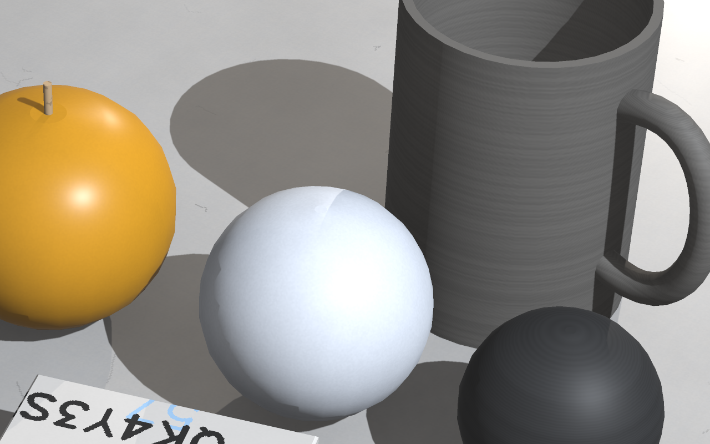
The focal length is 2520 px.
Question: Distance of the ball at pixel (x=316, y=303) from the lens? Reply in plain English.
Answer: The range from the camera to the ball at pixel (x=316, y=303) is 0.682 m.

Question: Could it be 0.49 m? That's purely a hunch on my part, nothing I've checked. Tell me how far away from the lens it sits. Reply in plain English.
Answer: The ball at pixel (x=316, y=303) has a depth from the camera of 0.682 m.

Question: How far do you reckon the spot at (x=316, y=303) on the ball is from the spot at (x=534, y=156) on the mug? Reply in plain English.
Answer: The segment joining the spot at (x=316, y=303) on the ball and the spot at (x=534, y=156) on the mug has a length of 0.079 m.

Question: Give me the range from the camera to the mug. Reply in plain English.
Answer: The range from the camera to the mug is 0.71 m.

